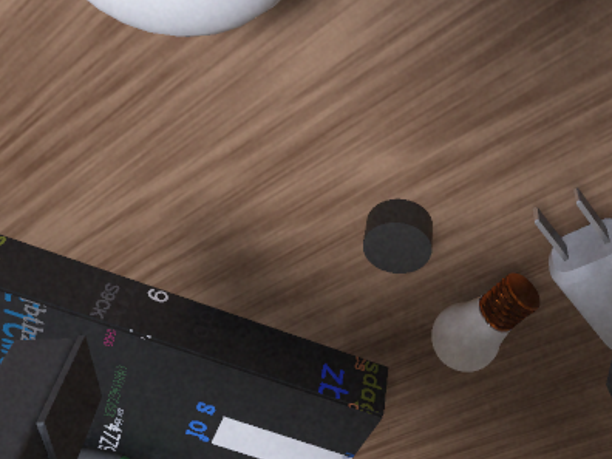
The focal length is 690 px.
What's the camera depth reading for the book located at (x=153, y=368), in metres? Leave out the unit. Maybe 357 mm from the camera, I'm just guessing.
0.252
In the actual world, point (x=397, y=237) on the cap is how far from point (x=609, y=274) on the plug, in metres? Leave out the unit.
0.061
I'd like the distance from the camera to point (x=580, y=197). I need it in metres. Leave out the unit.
0.184
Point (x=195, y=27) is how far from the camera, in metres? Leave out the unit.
0.13
